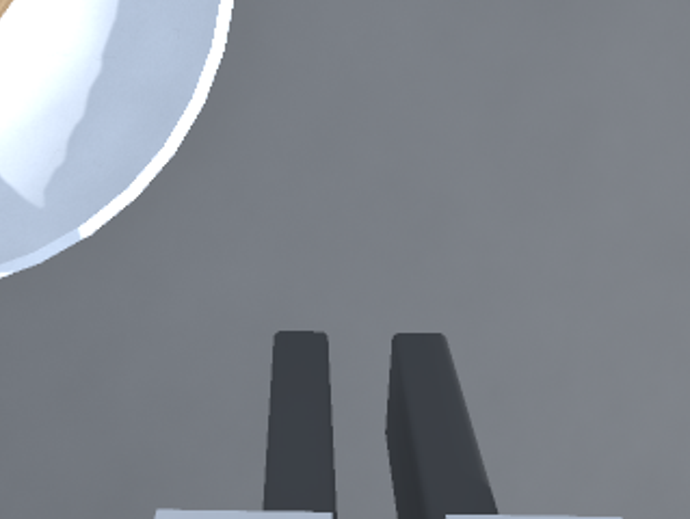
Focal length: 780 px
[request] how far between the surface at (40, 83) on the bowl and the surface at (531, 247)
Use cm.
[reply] 17 cm.
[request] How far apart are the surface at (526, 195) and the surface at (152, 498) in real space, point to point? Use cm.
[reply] 16 cm.
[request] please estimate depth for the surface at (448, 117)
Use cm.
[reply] 25 cm.
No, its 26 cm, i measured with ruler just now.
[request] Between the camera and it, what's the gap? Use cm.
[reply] 26 cm.
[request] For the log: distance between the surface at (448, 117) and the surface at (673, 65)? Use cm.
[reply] 9 cm.
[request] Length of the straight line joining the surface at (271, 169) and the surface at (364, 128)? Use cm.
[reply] 3 cm.
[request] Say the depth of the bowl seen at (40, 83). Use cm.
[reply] 21 cm.
